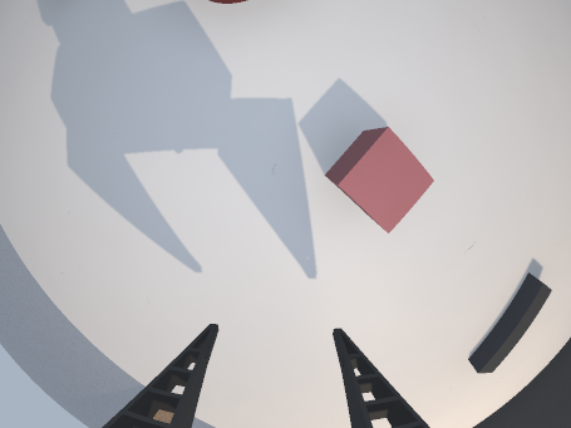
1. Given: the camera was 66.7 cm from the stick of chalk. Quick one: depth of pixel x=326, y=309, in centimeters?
Approximately 15.2 cm
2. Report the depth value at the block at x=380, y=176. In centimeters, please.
Approximately 9.5 cm
